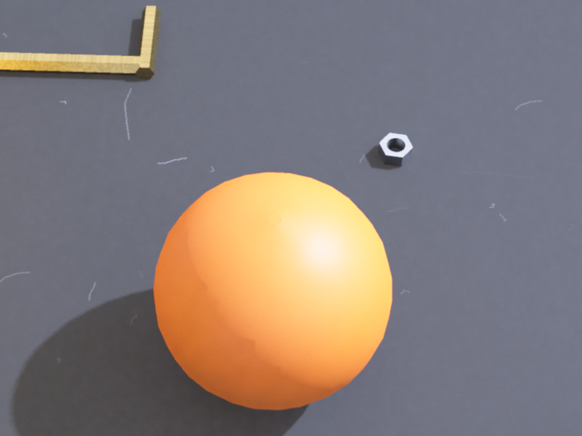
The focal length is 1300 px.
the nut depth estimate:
17.1in.
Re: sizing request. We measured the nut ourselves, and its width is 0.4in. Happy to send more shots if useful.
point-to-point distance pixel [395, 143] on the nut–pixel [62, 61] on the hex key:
4.5in.
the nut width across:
0.4in.
